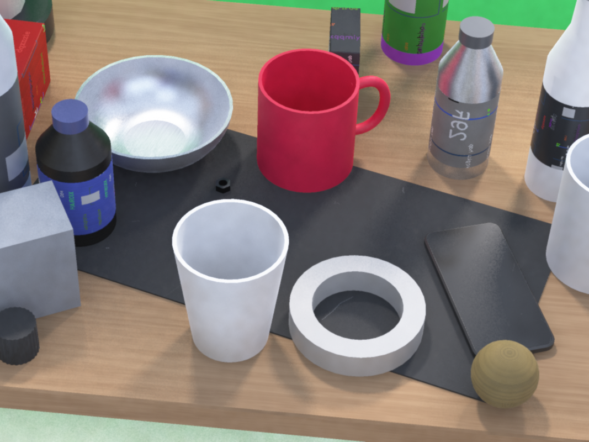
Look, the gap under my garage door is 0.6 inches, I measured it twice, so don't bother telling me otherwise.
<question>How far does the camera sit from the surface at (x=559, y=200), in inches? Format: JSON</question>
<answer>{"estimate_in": 49.7}</answer>
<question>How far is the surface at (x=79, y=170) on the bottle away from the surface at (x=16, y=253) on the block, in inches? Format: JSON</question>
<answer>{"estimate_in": 3.8}</answer>
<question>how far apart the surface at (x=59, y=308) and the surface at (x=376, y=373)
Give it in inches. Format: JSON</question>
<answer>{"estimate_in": 10.6}</answer>
